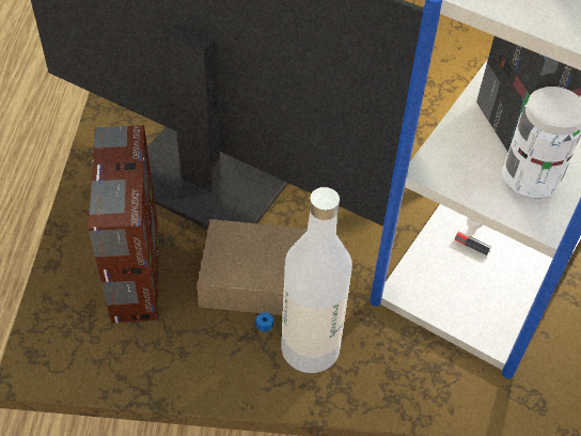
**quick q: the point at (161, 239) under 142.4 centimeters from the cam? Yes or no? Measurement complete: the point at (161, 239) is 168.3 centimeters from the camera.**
No

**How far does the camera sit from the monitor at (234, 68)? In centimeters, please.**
Approximately 150 centimeters

